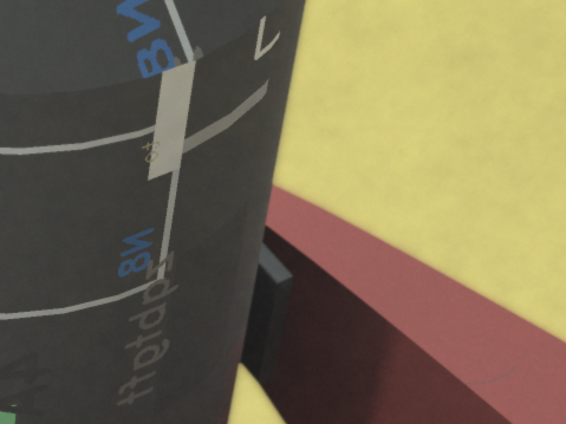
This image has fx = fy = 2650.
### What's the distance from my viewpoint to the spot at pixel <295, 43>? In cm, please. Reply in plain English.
Looks like 25.8 cm.

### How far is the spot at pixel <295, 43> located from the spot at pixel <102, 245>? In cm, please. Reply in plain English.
They're about 2.9 cm apart.

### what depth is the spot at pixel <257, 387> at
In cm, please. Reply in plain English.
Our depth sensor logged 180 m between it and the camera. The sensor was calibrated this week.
180 m can't be right. It looks like about 176.4 cm.

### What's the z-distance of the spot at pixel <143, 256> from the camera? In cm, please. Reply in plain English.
Approximately 25.2 cm.

